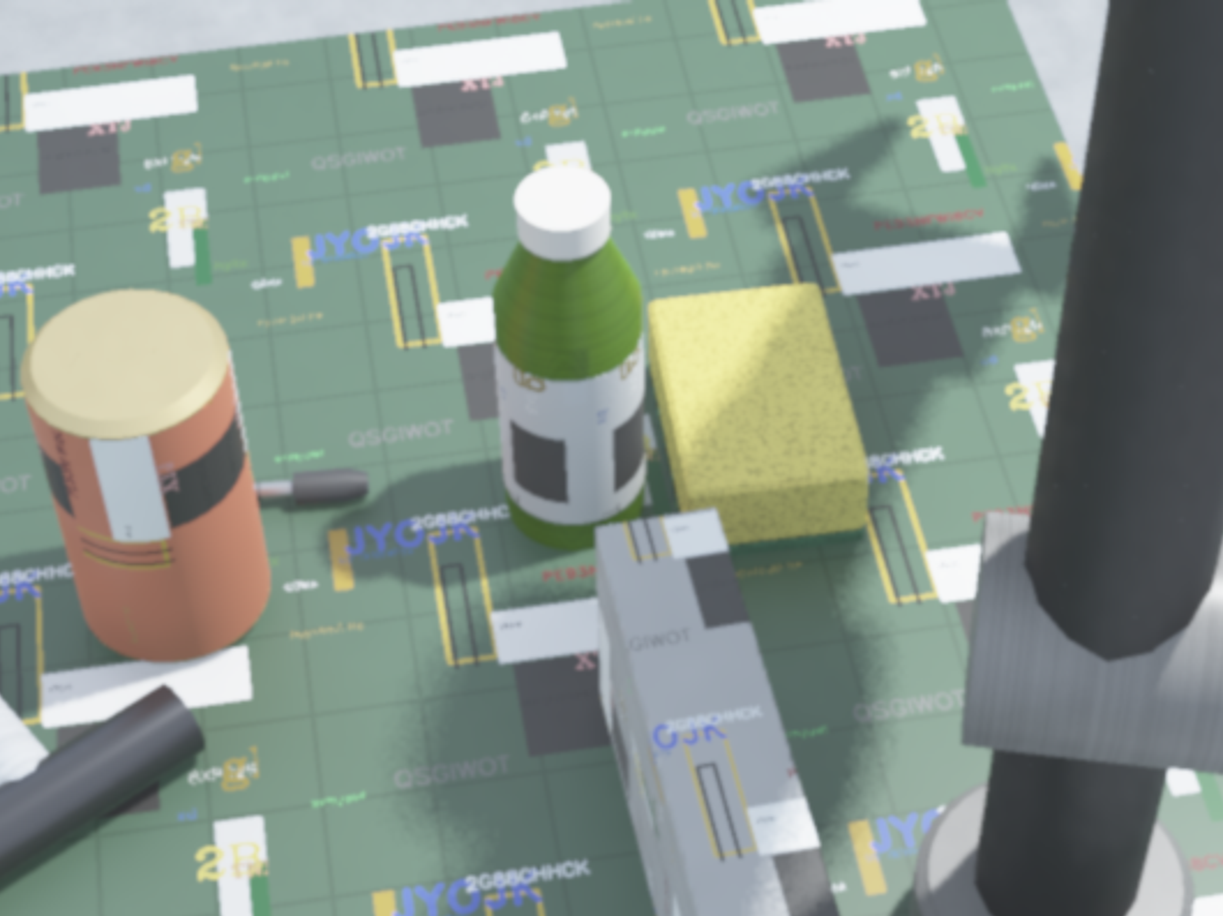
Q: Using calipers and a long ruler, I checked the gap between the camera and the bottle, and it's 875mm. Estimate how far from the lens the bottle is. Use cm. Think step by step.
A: Depth ≈ 87.5 cm (your figure)
There's nothing to calculate: the depth is 87.5 cm.
